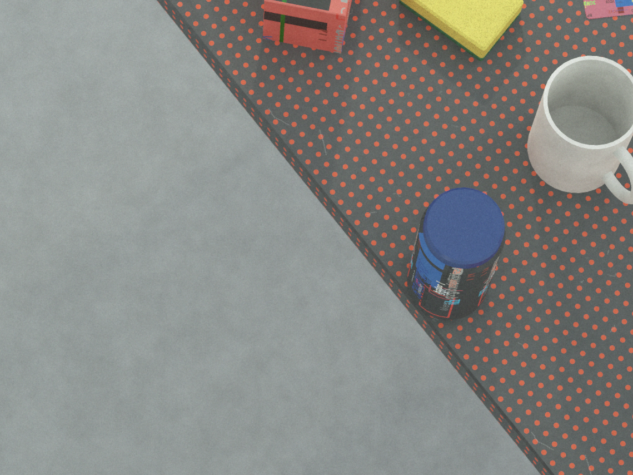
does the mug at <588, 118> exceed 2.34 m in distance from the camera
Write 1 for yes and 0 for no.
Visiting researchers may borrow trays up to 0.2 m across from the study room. 0.
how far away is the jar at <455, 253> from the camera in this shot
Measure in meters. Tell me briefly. The camera is separated from the jar at <455, 253> by 1.82 m.
